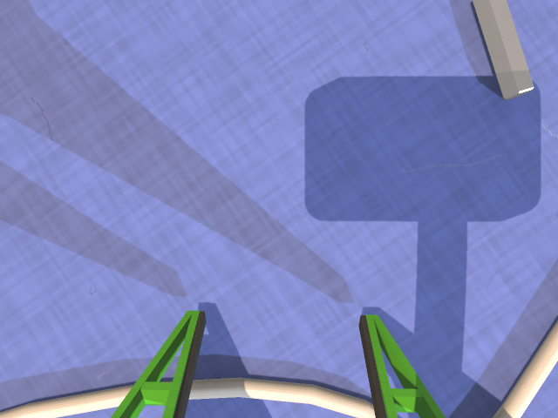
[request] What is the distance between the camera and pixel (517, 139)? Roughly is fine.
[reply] 0.13 metres
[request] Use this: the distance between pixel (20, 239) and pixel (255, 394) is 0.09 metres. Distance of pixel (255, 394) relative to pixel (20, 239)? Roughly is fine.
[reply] 0.09 metres
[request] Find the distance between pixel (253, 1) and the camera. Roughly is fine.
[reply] 0.13 metres
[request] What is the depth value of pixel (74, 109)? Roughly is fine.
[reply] 0.13 metres
